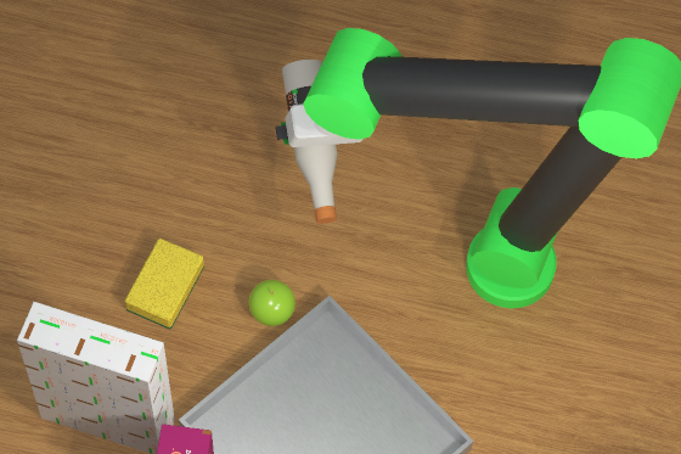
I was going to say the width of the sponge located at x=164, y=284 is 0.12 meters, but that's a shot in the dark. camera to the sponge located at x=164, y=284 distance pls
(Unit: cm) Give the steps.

True size ≈ 7.7 cm
Edge pixels: (141, 271), (187, 295)
Size in pixels = √((187 - 141)² + (295 - 271)²) = 52 px
Focal length ≈ 2010 px
Depth = focal length × true size / size in pixels = 2010 × 7.7 / 52 = 297.6 cm
